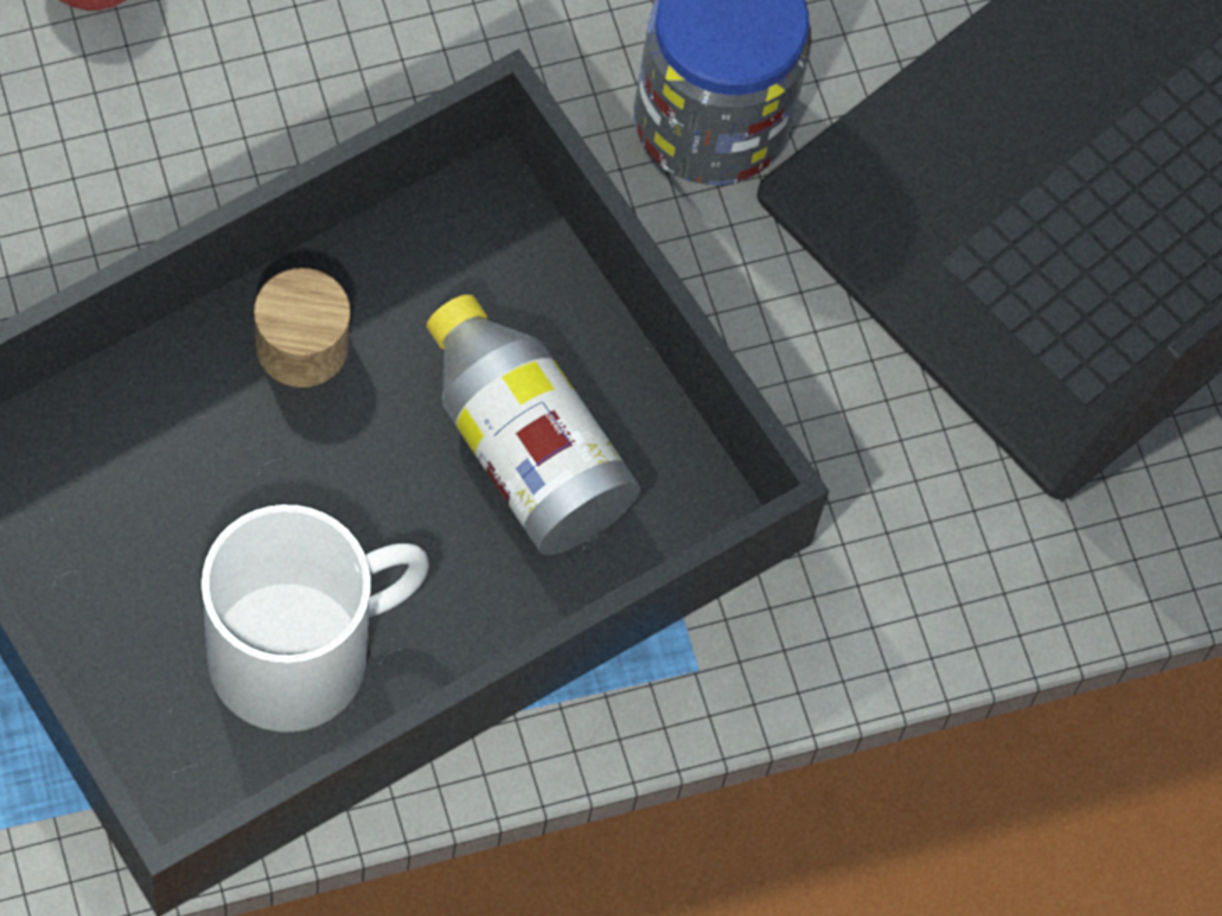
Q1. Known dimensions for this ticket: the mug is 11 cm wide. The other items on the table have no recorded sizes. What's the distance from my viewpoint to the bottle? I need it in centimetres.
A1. 234 cm

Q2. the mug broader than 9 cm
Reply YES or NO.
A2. YES

